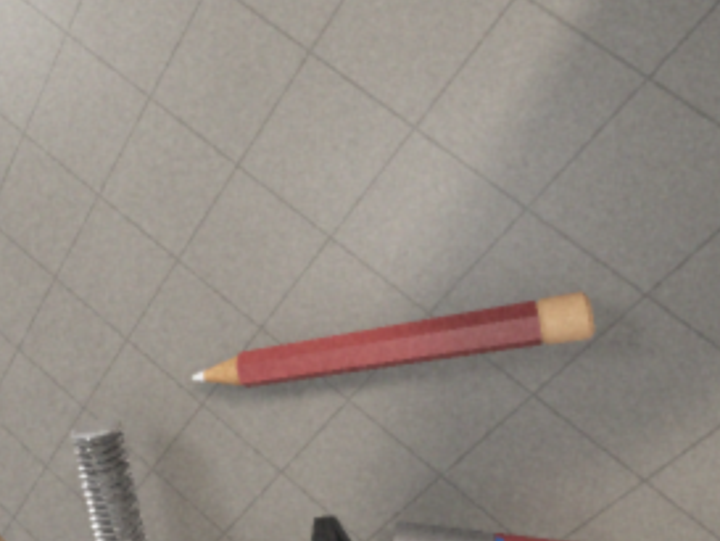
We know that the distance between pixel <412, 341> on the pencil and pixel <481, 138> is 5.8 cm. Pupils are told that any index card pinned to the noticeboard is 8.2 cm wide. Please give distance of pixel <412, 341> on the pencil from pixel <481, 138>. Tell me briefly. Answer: 5.8 cm
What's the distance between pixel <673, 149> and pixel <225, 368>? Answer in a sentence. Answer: I get 13.3 cm.
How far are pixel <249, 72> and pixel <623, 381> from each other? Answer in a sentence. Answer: It comes to 14 cm.
